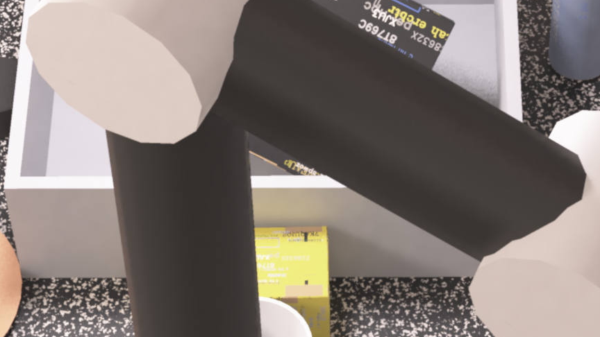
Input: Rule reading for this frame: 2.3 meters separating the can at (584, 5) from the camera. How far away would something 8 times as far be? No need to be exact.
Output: 18.4 meters
